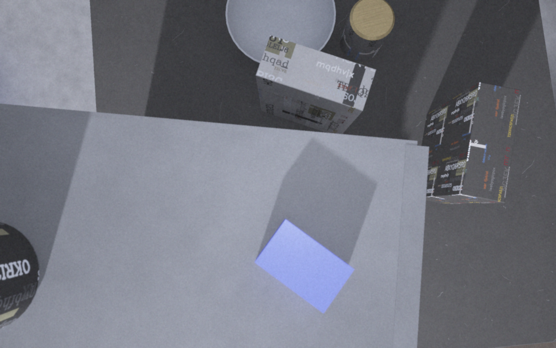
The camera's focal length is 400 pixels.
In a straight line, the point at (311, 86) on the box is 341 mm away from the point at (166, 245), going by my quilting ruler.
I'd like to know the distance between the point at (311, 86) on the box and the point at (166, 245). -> 341 mm
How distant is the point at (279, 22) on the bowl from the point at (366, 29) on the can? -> about 187 mm
